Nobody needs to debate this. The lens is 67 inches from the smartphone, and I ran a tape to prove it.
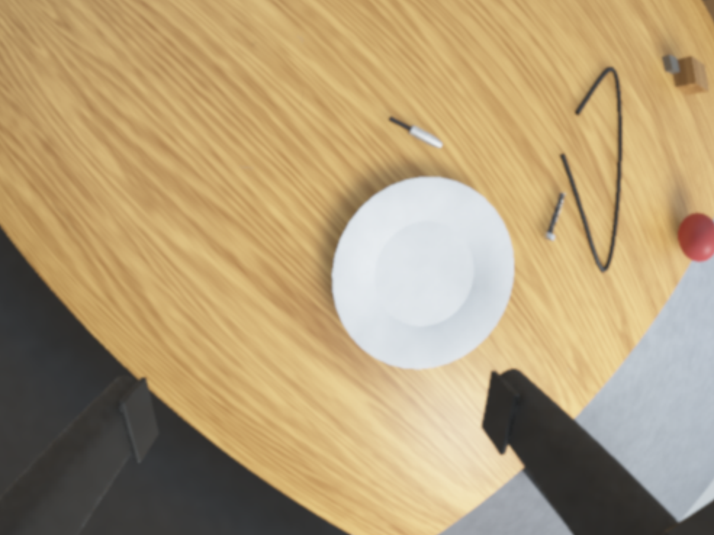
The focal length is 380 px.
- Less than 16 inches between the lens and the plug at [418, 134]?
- Yep.
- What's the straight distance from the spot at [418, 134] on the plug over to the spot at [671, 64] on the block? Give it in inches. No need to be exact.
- 14 inches.
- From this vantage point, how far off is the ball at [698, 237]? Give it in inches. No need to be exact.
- 12 inches.
